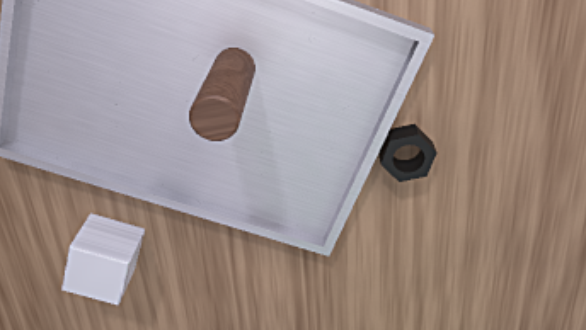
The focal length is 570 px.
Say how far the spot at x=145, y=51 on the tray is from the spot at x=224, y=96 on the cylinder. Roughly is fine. 3 inches
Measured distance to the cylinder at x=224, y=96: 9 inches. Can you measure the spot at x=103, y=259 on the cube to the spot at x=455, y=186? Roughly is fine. 8 inches
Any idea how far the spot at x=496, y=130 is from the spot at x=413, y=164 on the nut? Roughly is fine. 2 inches
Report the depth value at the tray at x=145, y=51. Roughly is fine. 11 inches
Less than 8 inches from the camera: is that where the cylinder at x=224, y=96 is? no
